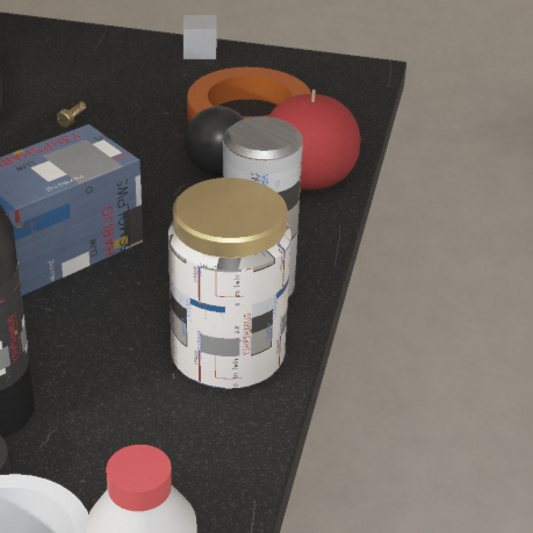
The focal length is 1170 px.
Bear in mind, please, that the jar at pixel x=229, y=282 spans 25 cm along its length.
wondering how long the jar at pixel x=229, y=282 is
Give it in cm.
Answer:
25 cm
